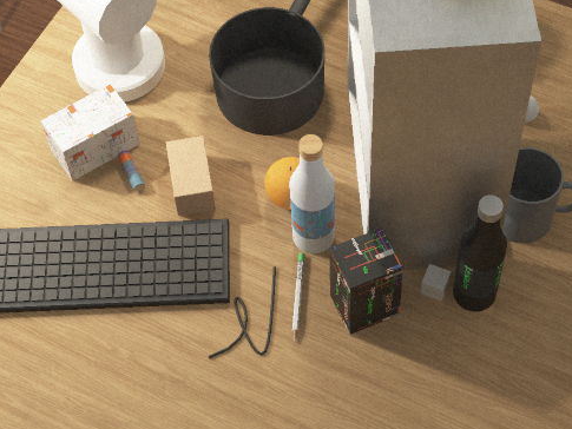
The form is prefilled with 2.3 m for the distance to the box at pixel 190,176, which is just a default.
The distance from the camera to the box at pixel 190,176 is 1.9 m.
